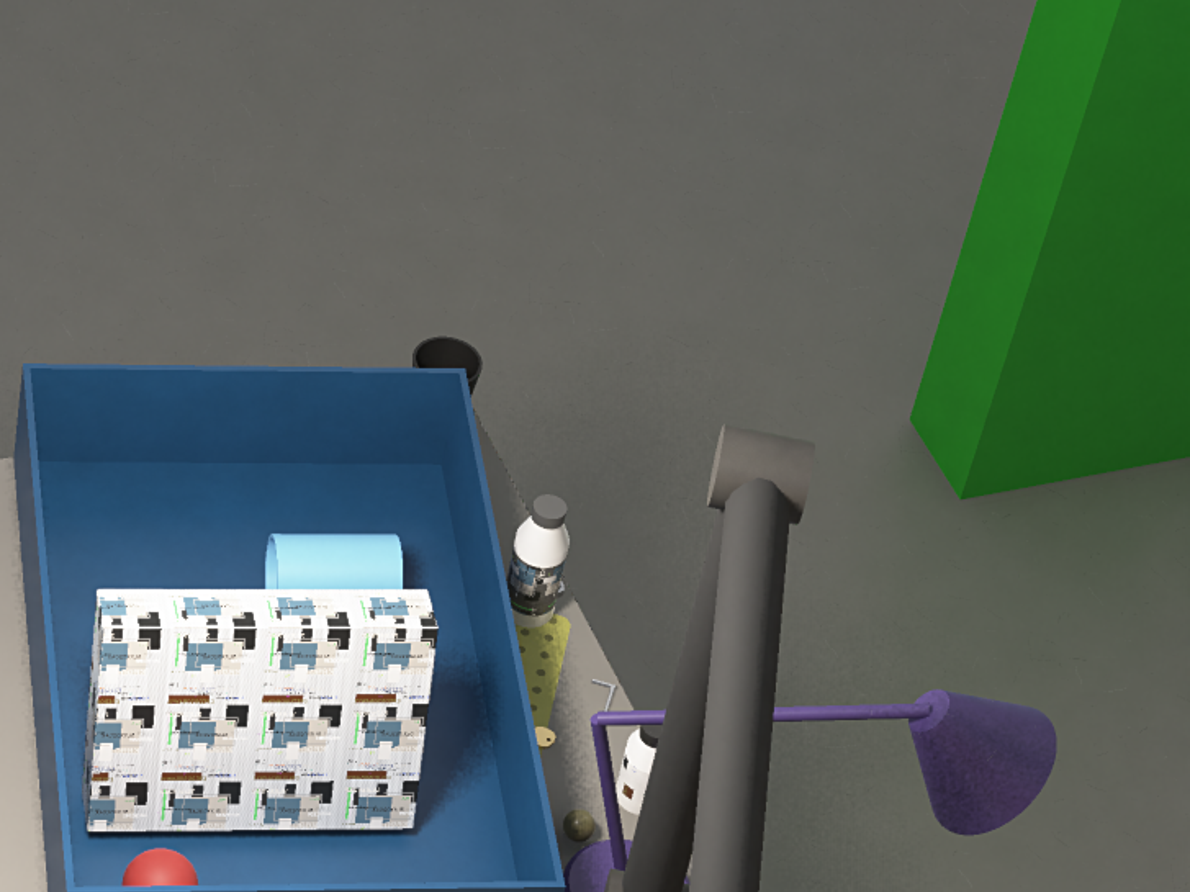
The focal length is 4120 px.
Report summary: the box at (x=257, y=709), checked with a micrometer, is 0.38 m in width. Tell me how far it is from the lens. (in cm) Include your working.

Physical span ≈ 38.0 cm (given)
Edges: (89, 710), (426, 710)
Span in pixels = 426 − 89 = 337 px
Depth = focal length × physical span ÷ span in pixels = 4120 × 38.0 ÷ 337 = 464.6 cm
